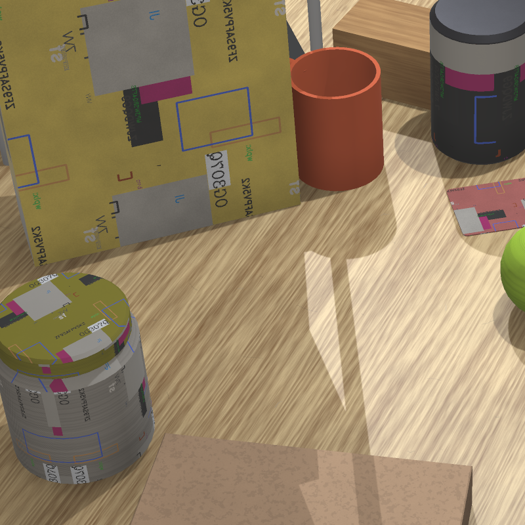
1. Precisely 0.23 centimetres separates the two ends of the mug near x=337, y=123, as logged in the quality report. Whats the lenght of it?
I think there's been a mix-up: it looks like 10.2 centimetres, not 0.23 centimetres.
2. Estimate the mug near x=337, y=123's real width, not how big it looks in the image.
6.1 centimetres
